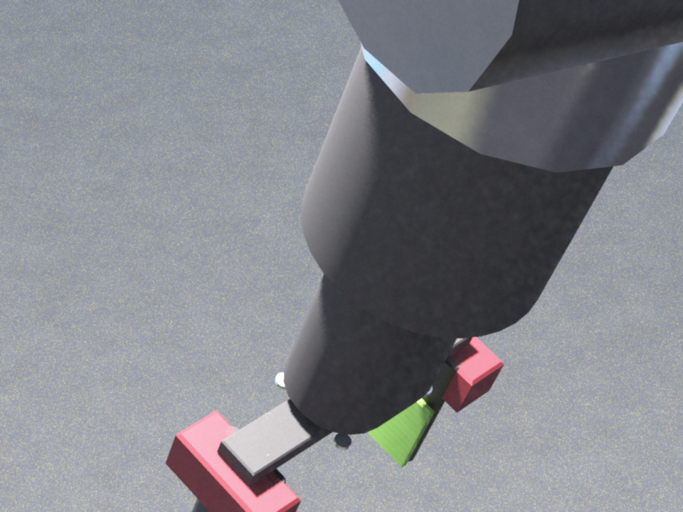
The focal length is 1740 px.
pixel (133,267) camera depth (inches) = 109.1
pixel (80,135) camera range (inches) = 124
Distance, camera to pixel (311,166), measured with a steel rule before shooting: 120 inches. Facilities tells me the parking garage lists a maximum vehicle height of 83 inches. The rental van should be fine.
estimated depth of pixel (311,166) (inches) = 120
